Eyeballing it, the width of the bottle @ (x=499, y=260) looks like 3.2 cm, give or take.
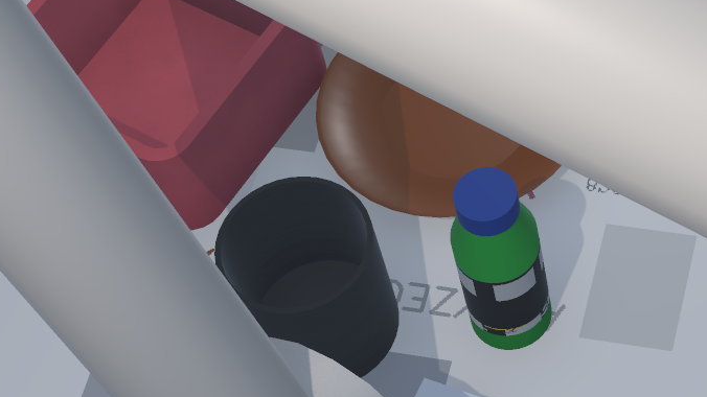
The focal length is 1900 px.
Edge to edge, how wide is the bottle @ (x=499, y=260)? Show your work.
Distance ≈ 90.7 cm
Endpoints: (457, 268), (540, 248)
Size in the image = sqrt((540 - 457)^2 + (268 - 248)^2) = 85 px
True size = distance * size in the image / focal length = 90.7 * 85 / 1900 = 4.1 cm
